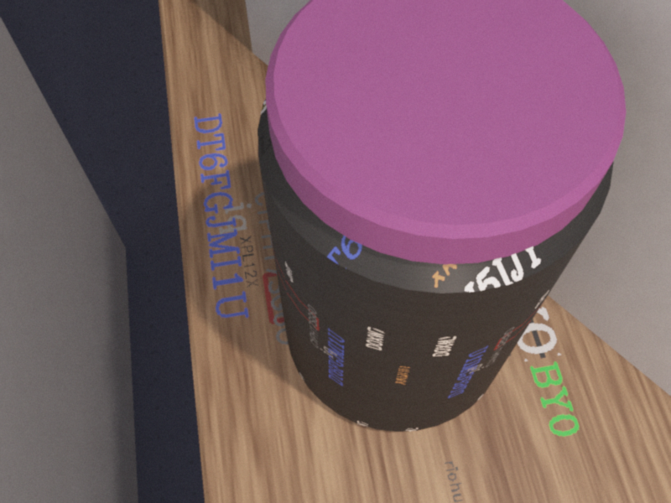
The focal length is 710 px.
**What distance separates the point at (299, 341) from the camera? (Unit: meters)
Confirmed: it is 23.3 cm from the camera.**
0.233

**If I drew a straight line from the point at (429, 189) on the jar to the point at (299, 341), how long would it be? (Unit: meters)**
0.105

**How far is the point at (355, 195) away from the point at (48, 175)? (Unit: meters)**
0.713

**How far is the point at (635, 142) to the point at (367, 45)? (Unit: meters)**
0.092

